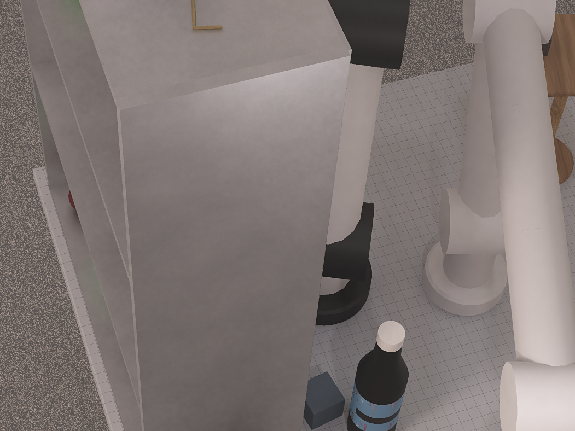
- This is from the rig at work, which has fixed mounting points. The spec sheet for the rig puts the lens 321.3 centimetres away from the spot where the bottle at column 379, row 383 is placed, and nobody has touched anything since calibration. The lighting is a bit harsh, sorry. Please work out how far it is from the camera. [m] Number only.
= 3.213
